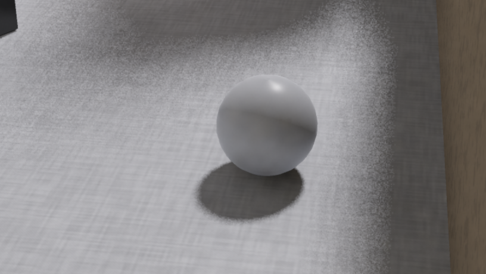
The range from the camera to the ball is 23.9 cm.
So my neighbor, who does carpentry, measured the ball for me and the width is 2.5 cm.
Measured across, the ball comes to 2.5 cm.
